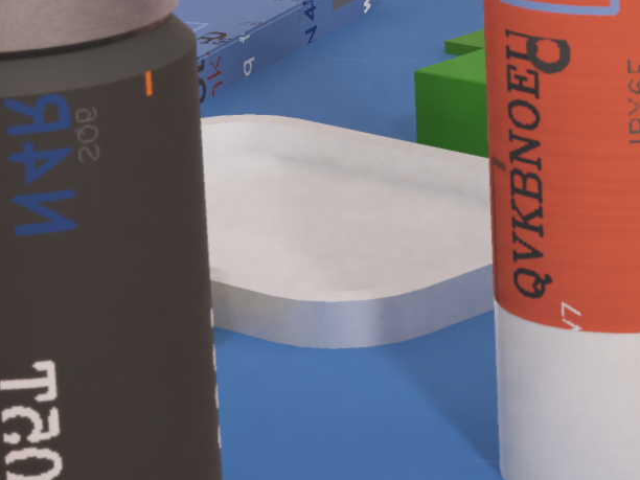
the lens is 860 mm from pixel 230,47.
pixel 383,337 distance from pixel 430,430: 48 mm
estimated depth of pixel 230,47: 860 mm
